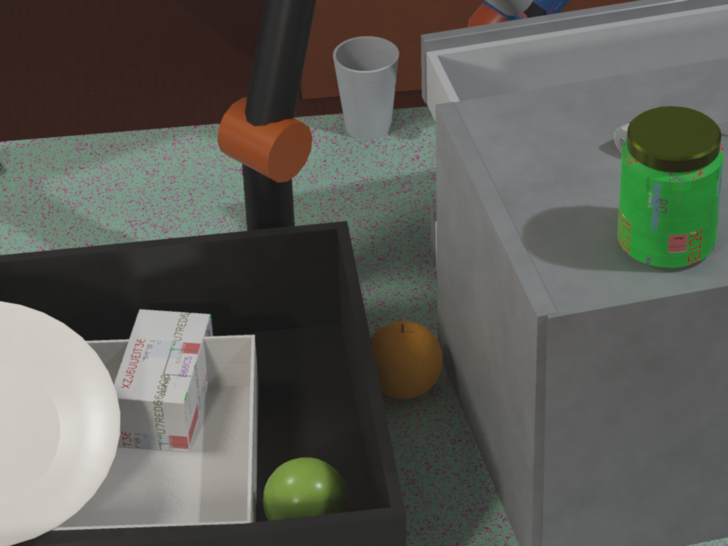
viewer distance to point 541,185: 1.92m
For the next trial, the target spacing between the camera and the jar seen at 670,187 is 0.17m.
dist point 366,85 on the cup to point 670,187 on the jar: 0.7m
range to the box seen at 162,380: 2.07m
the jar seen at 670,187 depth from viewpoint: 1.77m
